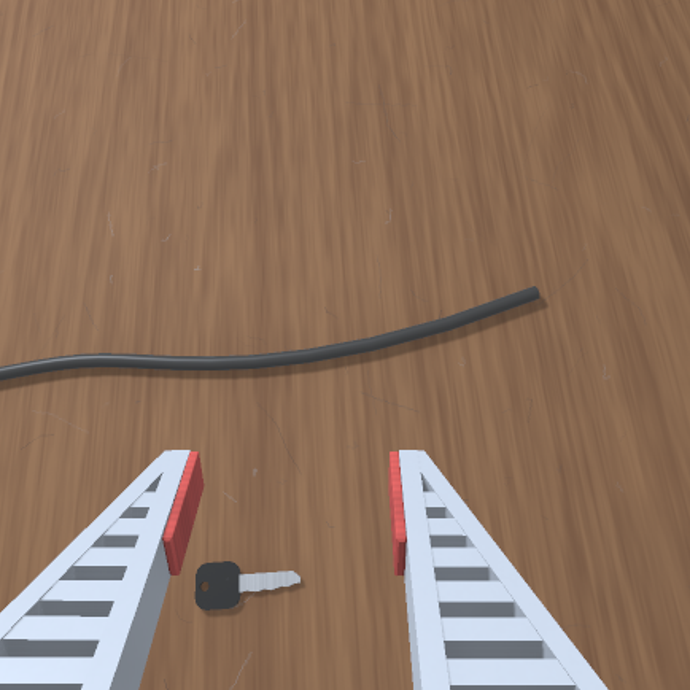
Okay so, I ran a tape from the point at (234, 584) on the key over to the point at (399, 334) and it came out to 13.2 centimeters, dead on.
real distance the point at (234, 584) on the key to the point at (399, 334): 13.2 centimeters
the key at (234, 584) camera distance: 27.6 centimeters
